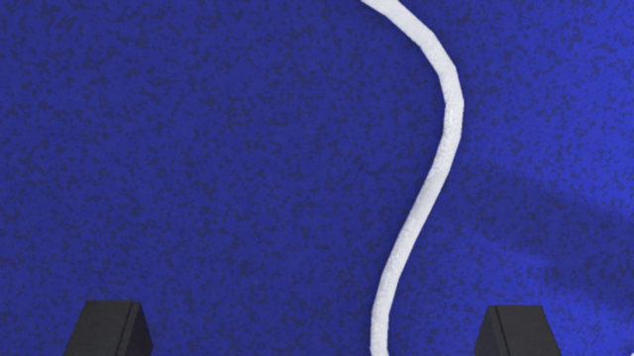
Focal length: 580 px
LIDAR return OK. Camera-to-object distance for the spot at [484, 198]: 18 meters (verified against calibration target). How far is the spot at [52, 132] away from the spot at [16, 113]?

Approx. 0.012 meters.

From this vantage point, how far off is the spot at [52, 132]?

Approx. 0.192 meters.

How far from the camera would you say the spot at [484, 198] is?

I think there's been a mix-up: it looks like 0.205 meters, not 18 meters.

